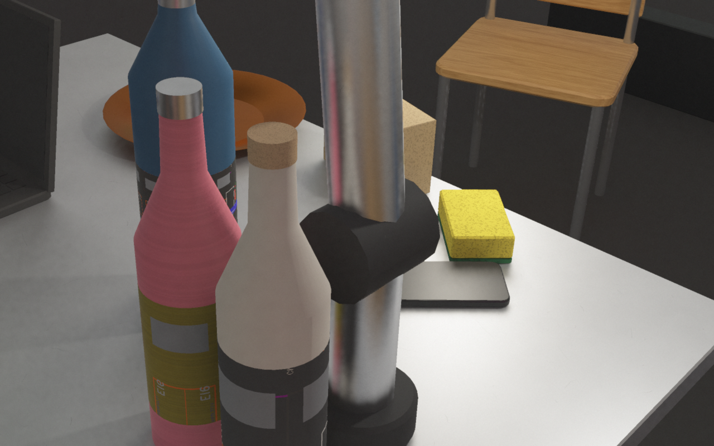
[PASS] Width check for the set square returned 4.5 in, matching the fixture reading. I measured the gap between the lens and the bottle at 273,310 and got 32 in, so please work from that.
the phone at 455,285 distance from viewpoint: 50.9 in
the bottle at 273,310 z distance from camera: 32 in
